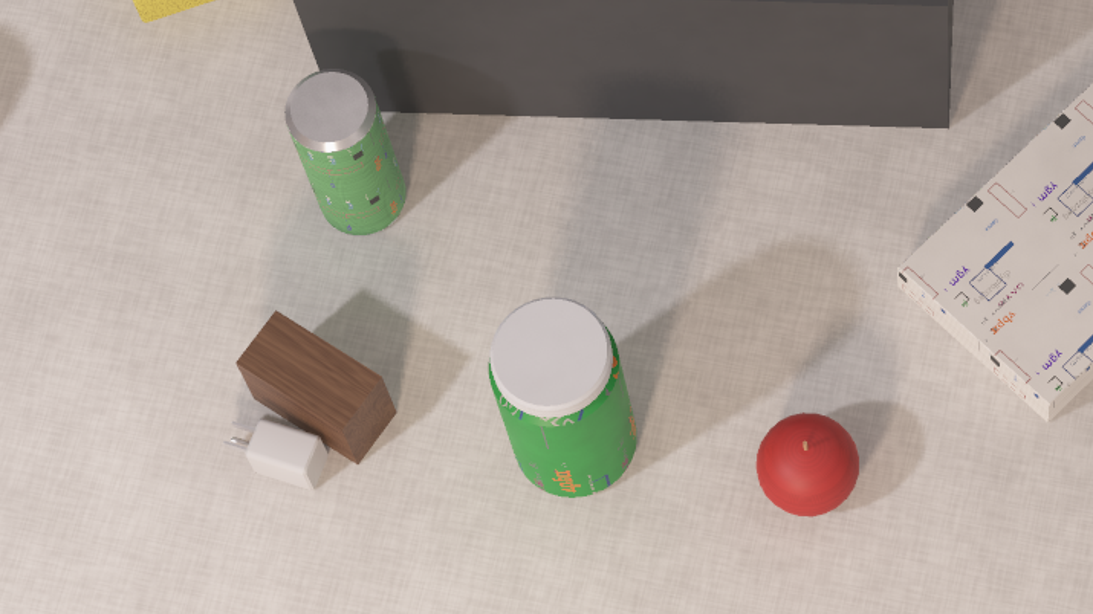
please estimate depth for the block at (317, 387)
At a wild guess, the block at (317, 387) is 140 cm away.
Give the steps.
True size ≈ 9.2 cm
Opposite edges: (249, 344), (382, 428)
Size in the image = √((382 - 249)² + (428 - 344)²) = 157 px
Focal length ≈ 3640 px
Depth = focal length × true size / size in the image = 3640 × 9.2 / 157 = 213.3 cm
